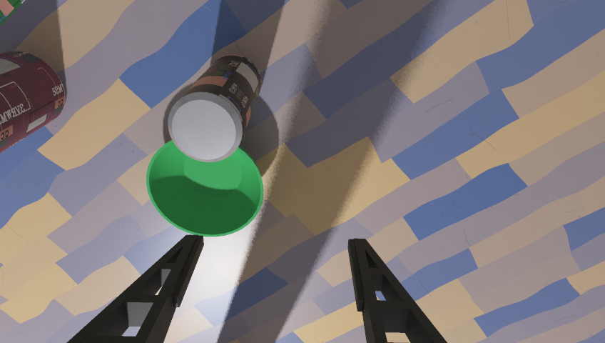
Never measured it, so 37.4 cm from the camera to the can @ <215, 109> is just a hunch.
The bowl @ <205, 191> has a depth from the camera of 46.4 cm.
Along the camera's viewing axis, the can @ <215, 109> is 28.4 cm out.
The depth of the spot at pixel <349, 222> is 48.4 cm.
